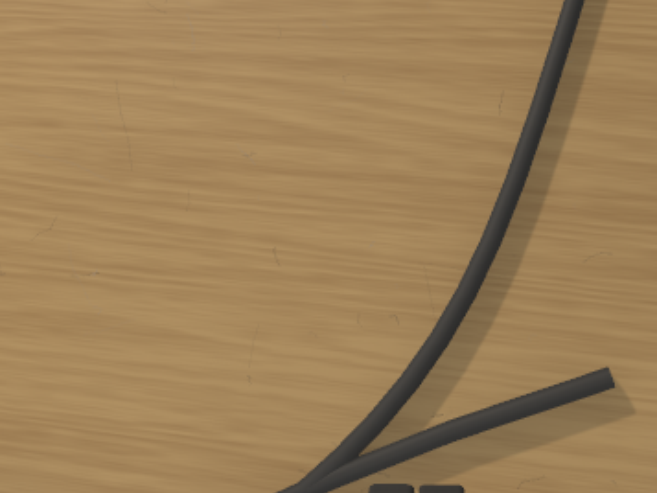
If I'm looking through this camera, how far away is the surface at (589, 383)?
198 mm

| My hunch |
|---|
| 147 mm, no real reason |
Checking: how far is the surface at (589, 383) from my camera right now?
198 mm

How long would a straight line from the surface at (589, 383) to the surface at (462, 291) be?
46 mm

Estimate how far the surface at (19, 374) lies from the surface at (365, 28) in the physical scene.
156 mm

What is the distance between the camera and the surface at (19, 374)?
254 mm

